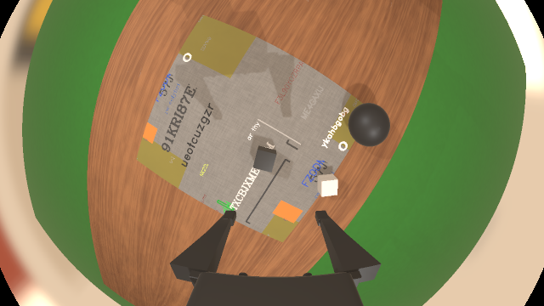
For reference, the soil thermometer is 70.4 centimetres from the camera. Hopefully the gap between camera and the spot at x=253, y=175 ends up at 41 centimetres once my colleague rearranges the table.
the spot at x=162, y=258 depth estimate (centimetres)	35.7
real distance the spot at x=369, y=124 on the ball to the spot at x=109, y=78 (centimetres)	49
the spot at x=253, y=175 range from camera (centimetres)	30.2
